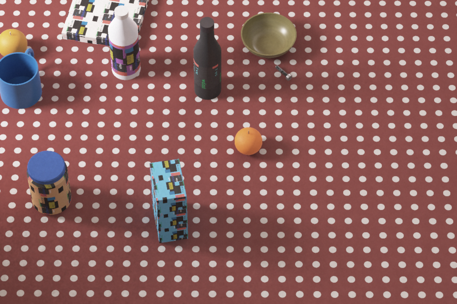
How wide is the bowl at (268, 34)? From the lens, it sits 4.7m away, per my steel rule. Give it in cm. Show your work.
Depth ≈ 470.0 cm (given)
Opposite edges: (241, 35), (296, 35)
Size in pixels = 296 - 241 = 55 px
Focal length ≈ 1480 px
Physical size = depth × size in pixels / focal length = 470.0 × 55 / 1480 = 17.5 cm
